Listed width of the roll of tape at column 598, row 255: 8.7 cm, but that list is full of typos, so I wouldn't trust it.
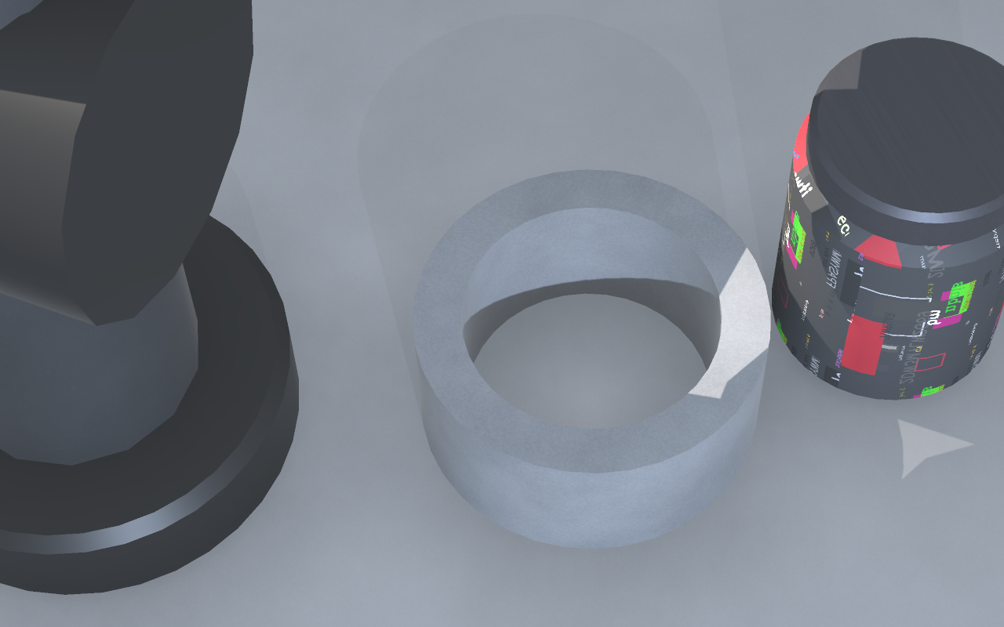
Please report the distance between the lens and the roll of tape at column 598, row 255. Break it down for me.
True size: about 10.1 cm
Edge pixels: (418, 374), (769, 342)
Size in pixels = sqrt((769 - 418)^2 + (374 - 342)^2) = 352 px
Focal length: about 2170 px
Depth = focal length * true size / size in pixels = 2170 * 10.1 / 352 = 62.3 cm
